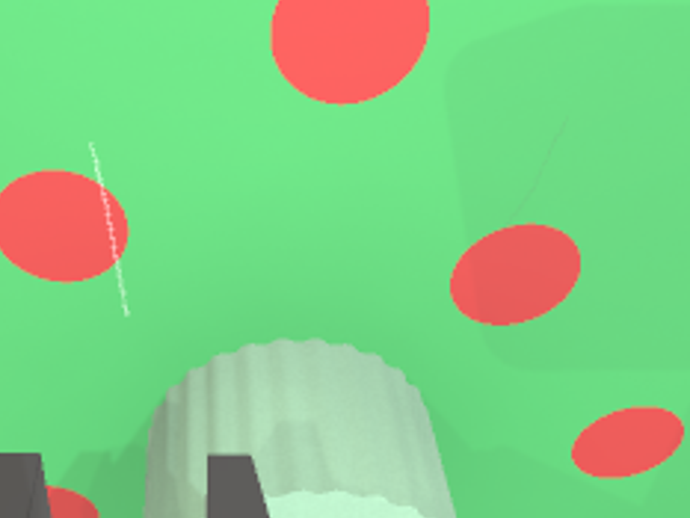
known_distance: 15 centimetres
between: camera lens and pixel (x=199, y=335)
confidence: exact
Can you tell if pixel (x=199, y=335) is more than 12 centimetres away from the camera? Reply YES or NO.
YES
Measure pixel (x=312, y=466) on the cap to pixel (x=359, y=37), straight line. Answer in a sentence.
The Euclidean distance from pixel (x=312, y=466) on the cap to pixel (x=359, y=37) measures 6.1 centimetres.
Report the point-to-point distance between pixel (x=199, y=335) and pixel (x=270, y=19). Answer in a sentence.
A string stretched from pixel (x=199, y=335) to pixel (x=270, y=19) would measure 5.6 centimetres.
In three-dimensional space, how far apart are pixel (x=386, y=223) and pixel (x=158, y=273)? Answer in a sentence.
Measured point to point, pixel (x=386, y=223) and pixel (x=158, y=273) are 3.7 centimetres apart.
